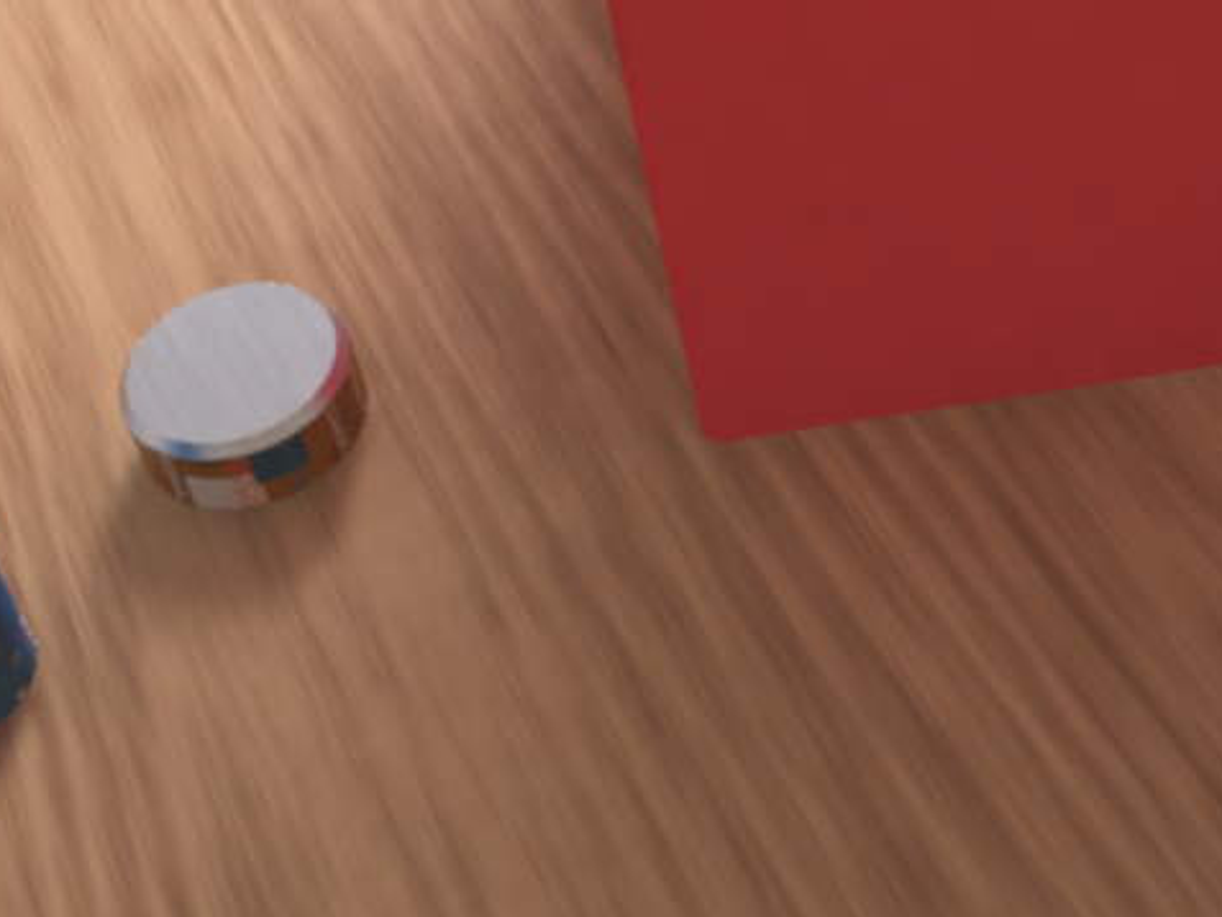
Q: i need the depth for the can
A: 0.976 meters
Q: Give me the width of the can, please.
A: 0.082 meters
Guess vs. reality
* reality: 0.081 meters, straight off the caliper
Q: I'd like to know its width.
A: 0.081 meters
